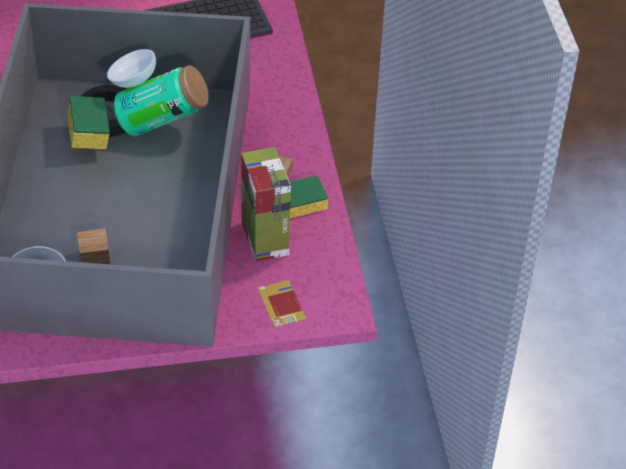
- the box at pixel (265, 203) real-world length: 0.19 m
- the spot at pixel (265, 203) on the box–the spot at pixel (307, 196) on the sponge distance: 0.17 m
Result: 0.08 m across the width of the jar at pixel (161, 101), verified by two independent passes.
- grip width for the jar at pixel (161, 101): 0.08 m
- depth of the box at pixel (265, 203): 2.49 m
